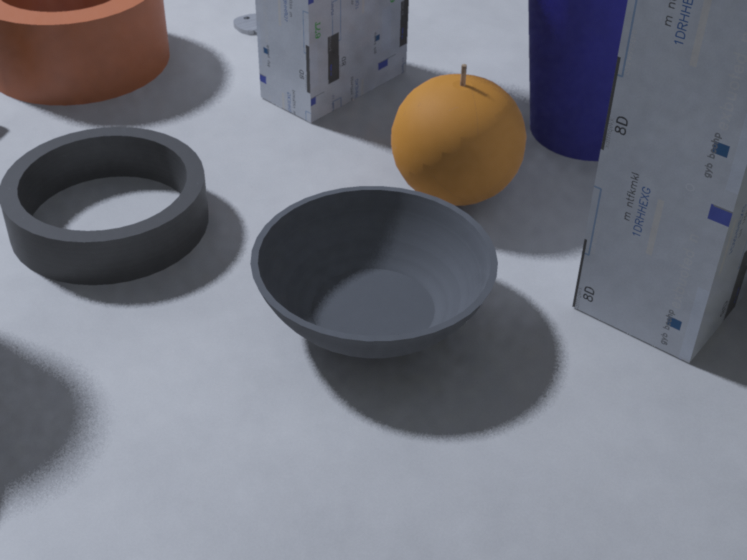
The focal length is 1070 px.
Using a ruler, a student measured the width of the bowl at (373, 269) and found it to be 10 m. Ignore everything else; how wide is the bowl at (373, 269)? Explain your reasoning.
10 m can't be right, so I'll go by the picture.
Distance from the camera ≈ 42.9 cm
Edges: (252, 272), (497, 272)
Apparent span = 497 − 252 = 245 px
True span = distance from the camera × apparent span ÷ focal length = 42.9 × 245 ÷ 1070 = 9.8 cm
